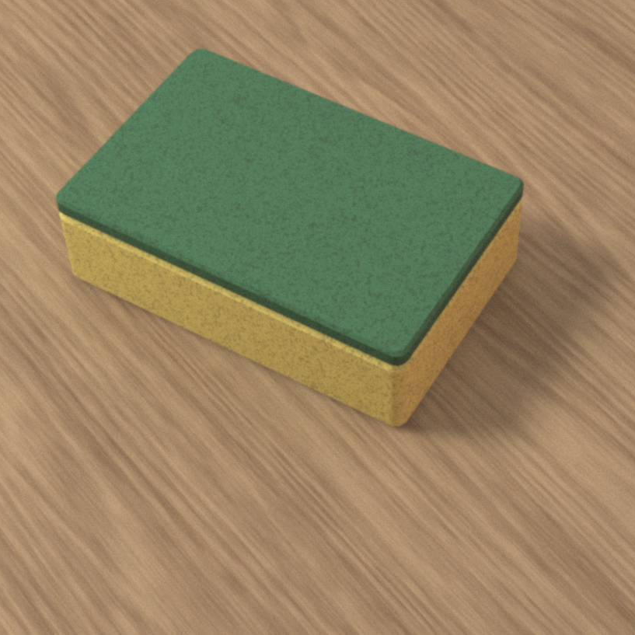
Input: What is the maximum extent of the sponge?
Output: about 4.7 inches
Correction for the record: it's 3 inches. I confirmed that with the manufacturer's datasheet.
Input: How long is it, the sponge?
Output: 3 inches
